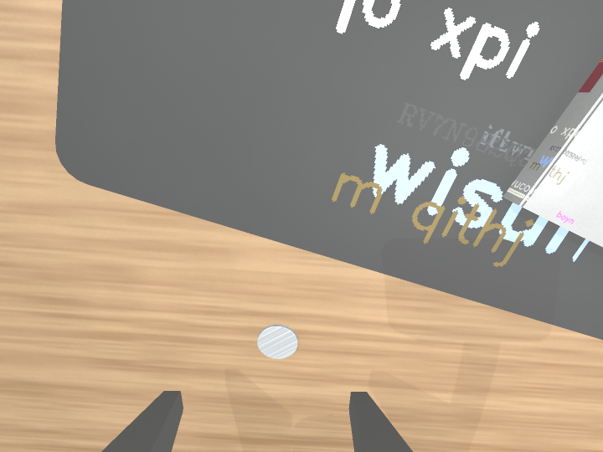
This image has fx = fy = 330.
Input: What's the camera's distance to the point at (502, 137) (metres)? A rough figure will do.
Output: 0.13 m
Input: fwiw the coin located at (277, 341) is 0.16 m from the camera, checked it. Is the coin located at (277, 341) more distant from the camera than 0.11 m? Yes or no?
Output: yes
